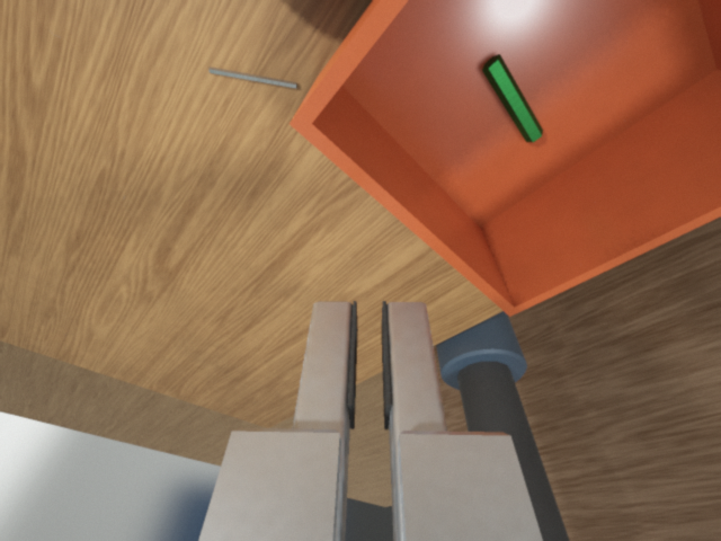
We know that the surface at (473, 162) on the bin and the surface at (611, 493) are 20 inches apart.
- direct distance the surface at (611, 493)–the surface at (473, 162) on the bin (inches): 20
